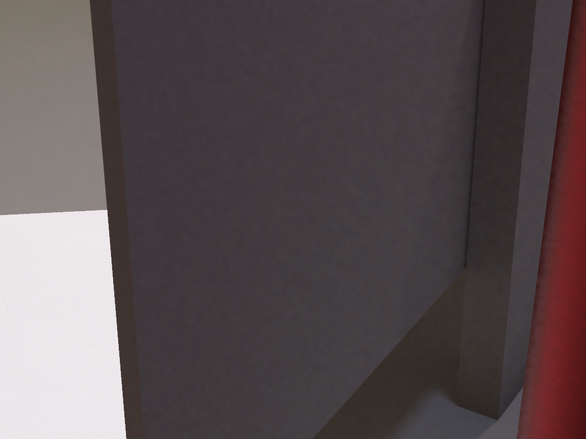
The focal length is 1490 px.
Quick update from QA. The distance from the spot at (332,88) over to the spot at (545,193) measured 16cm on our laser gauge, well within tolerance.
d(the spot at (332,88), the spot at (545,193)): 16cm.
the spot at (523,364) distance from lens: 59cm.
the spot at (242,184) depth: 39cm.
